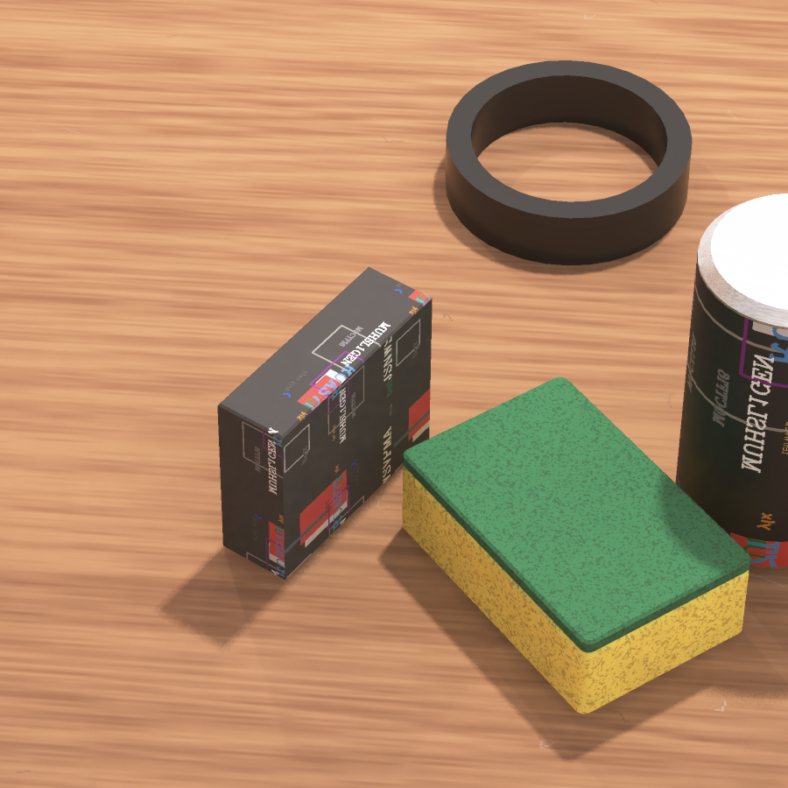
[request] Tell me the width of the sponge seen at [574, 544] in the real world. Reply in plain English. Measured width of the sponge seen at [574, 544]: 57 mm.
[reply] The true width of the sponge seen at [574, 544] is 57 mm.
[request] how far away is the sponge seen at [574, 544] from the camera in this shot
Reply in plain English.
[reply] The z-distance from the camera to the sponge seen at [574, 544] is 823 mm.
